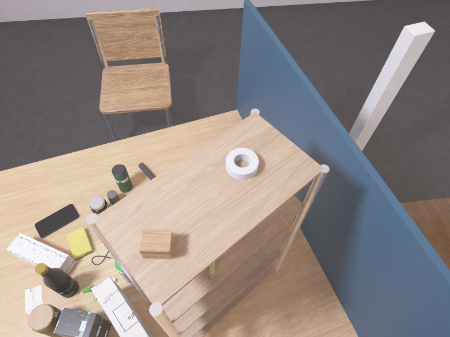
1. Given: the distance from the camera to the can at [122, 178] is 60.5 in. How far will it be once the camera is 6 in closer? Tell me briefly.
That would be 54.5 in.
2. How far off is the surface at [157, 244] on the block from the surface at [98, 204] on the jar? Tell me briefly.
I get 36.8 in.
